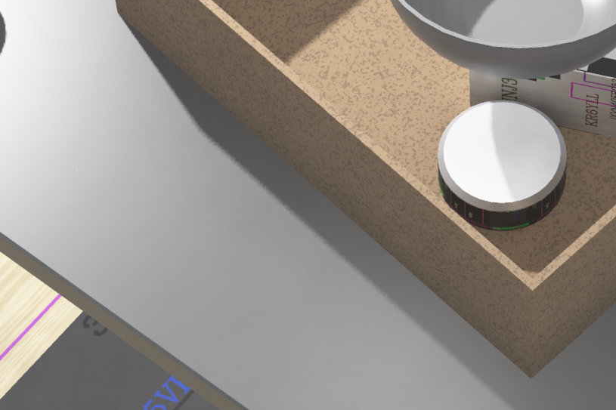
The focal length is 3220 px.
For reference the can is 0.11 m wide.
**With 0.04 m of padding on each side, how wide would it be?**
0.19 m

